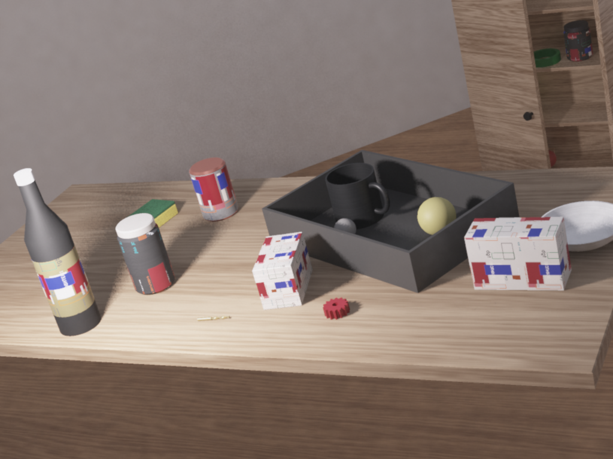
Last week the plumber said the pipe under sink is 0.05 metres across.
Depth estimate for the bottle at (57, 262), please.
Somewhere near 1.9 metres.

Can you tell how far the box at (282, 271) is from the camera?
The depth is 1.84 metres.

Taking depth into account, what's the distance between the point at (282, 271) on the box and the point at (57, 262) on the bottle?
Just about 0.39 metres.

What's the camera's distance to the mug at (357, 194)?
It's 2.03 metres away.

